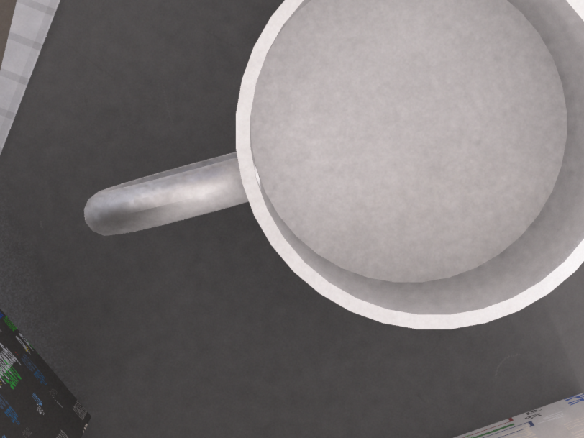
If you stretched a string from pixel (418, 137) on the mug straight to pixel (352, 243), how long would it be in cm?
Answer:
3 cm
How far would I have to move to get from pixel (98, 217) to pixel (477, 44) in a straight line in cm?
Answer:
11.7 cm
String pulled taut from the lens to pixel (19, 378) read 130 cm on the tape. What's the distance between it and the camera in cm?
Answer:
130 cm
